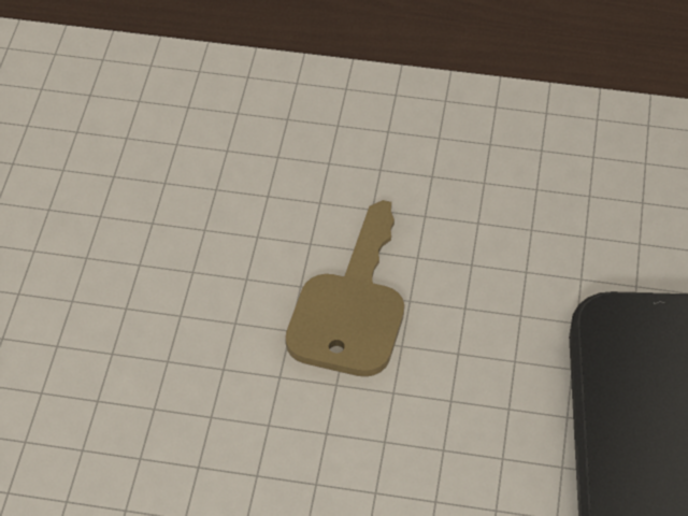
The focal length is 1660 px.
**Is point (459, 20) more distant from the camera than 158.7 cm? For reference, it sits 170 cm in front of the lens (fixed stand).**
yes

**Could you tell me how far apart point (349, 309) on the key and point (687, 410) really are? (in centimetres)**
Straight line: 8.4 cm.

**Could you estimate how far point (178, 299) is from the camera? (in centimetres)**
Depth: 40.9 cm.

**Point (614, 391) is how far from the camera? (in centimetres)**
It's 38.3 cm away.

